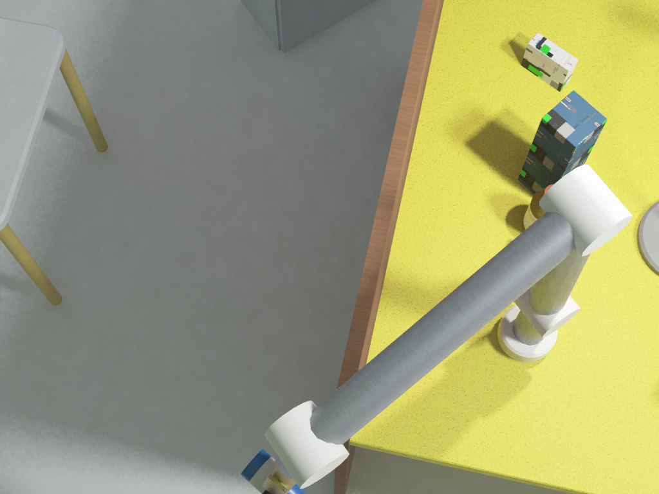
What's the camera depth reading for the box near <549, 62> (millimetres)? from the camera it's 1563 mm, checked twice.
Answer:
1563 mm
